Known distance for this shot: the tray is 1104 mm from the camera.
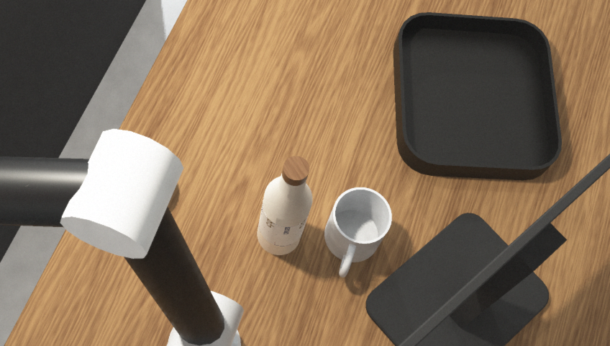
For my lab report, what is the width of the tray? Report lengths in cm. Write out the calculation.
Distance = 110.4 cm, as given
Edges: (395, 96), (555, 96)
Span in the image = 555 − 395 = 160 px
Focal length ≈ 850 px
Real span = distance × span in the image / focal length = 110.4 × 160 / 850 = 20.8 cm
